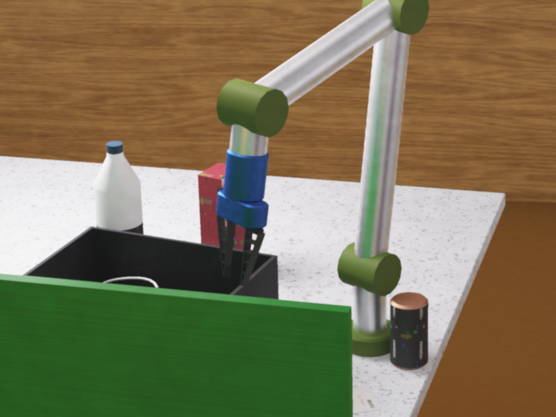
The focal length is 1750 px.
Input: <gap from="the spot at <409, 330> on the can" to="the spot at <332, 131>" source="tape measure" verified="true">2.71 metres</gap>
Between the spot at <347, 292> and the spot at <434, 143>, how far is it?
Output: 2.35 metres
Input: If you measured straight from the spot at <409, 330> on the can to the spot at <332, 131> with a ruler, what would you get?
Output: 2.71 metres
